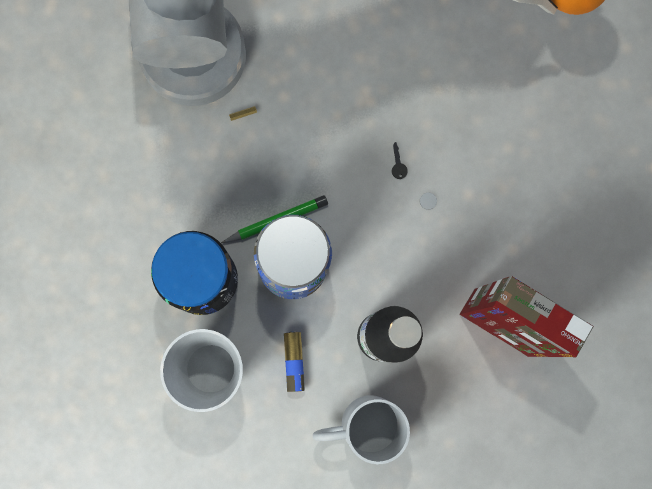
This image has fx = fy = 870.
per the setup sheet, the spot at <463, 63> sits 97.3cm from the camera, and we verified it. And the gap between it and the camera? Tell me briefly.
The camera sees the spot at <463, 63> at a depth of 97.3cm.
